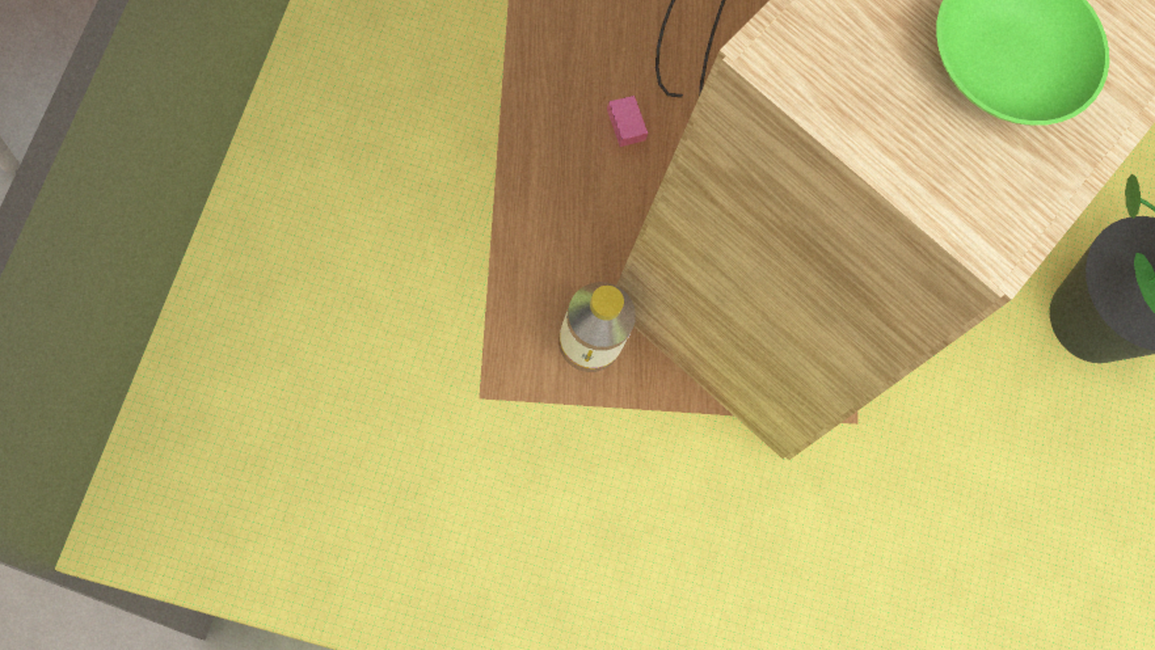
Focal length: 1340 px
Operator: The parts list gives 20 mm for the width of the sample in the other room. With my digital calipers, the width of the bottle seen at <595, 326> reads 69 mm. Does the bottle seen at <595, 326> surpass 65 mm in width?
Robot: Yes.
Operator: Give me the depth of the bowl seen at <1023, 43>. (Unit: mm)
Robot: 1006 mm.
